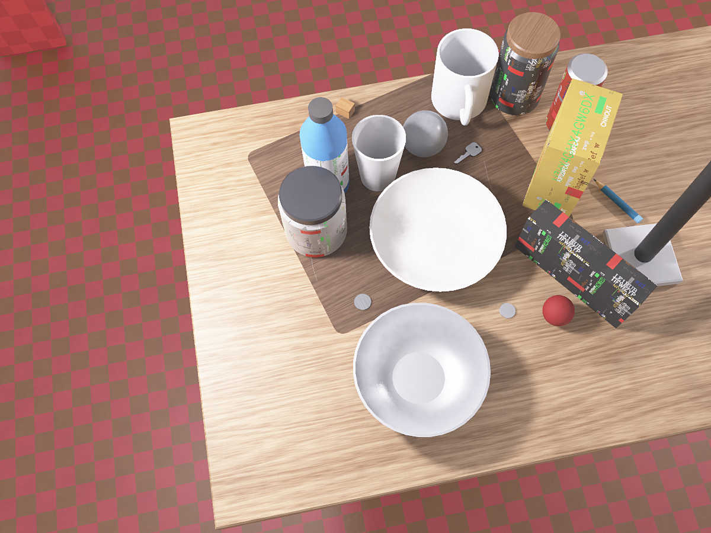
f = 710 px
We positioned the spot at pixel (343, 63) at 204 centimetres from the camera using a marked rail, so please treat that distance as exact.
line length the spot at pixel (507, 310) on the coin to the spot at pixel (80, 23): 173 centimetres
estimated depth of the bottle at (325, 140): 89 centimetres
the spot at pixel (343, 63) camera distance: 204 centimetres
